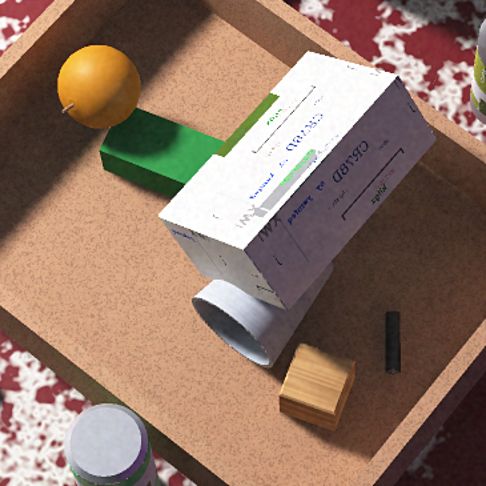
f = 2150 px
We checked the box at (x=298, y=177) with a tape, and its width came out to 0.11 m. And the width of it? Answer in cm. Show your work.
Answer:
Physical size ≈ 11.0 cm (your figure)
So the width is 11.0 cm.
